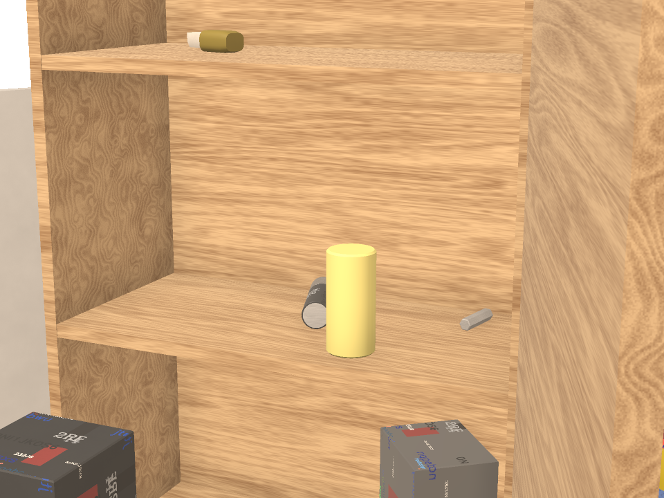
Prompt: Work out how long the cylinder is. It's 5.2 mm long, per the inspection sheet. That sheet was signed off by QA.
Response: It looks closer to 77 mm, so I'd double-check that 5.2 mm.

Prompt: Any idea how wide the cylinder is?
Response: 33 mm

